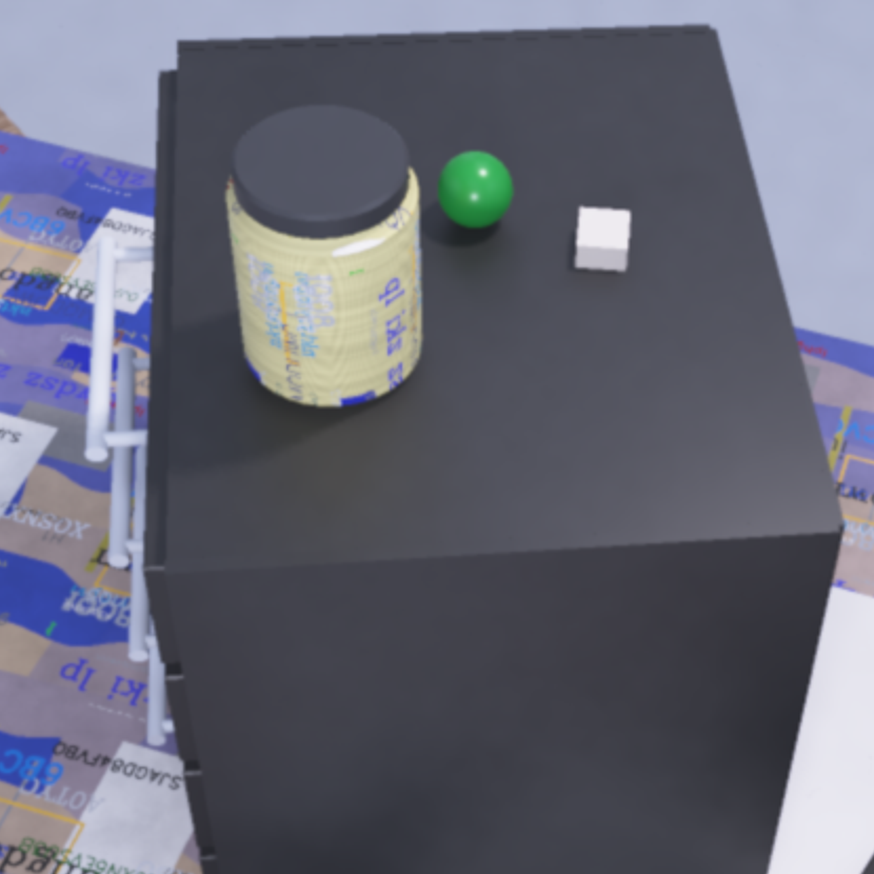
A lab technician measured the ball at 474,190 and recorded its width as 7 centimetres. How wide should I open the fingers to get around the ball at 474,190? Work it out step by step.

Physical size = 7.0 cm (given)
Answer: 7.0 cm
